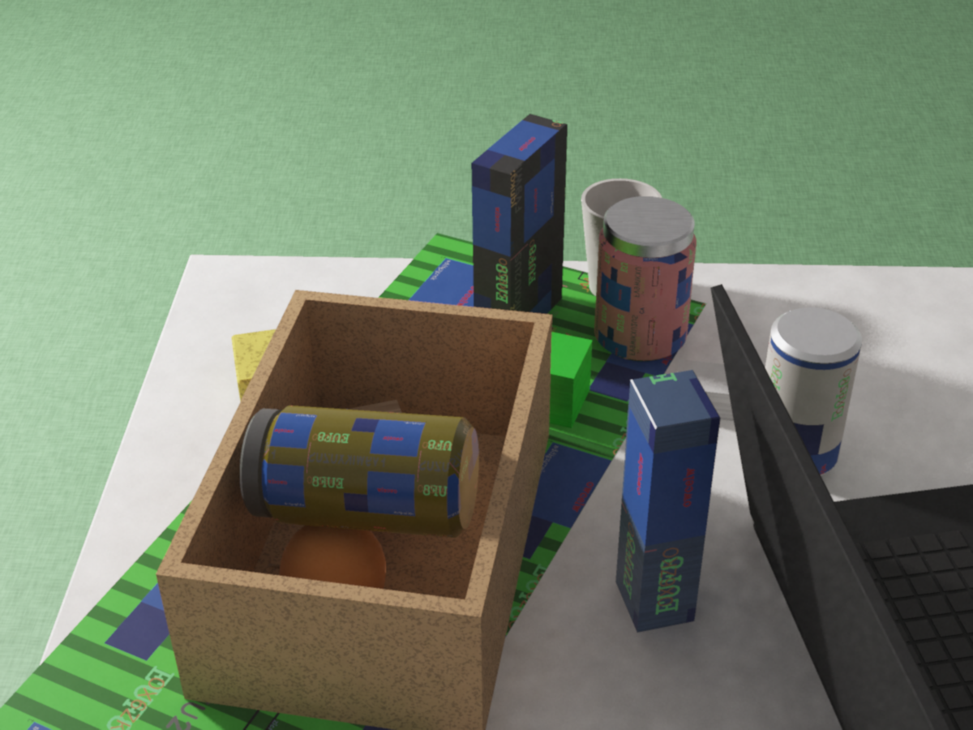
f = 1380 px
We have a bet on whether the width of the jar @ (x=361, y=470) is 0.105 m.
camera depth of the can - 1.003 m
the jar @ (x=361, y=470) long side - 0.155 m
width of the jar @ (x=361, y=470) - 0.077 m
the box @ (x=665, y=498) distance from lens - 0.875 m
